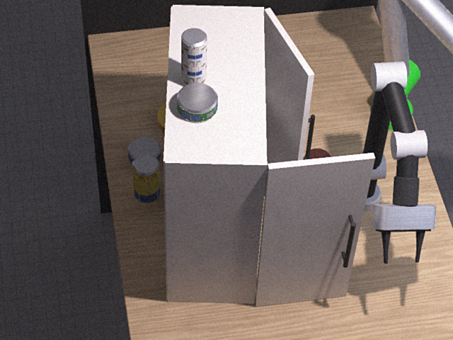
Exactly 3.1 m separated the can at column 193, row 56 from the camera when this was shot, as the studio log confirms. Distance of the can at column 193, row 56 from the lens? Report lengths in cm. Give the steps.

Depth ≈ 310.0 cm, as given
So the depth is 310.0 cm.
